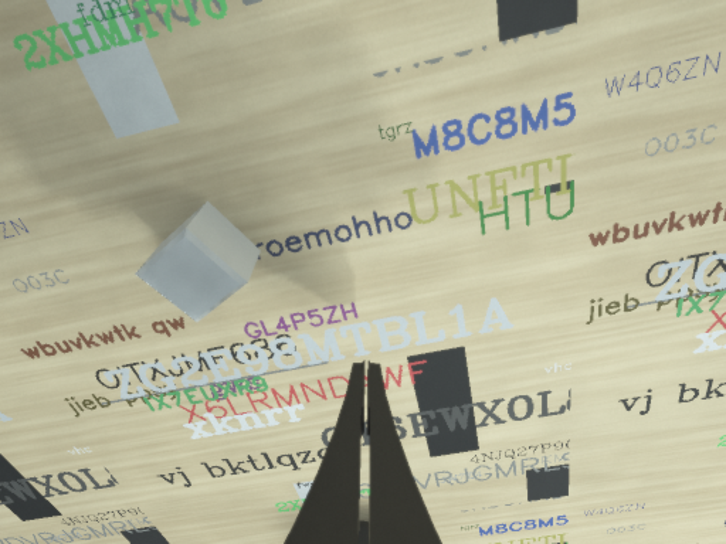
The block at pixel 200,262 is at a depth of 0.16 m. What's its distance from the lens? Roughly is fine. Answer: The answer is 0.16 m.
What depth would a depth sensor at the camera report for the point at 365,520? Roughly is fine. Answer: It's 0.3 m away.
